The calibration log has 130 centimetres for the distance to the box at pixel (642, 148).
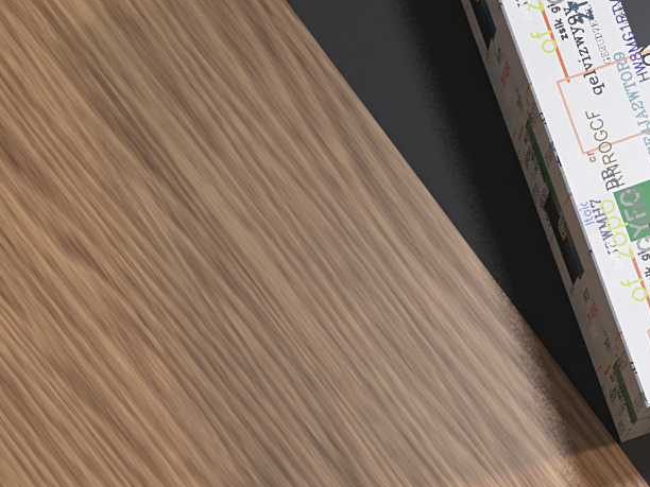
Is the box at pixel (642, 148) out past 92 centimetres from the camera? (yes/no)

yes

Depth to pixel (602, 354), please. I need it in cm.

~135 centimetres

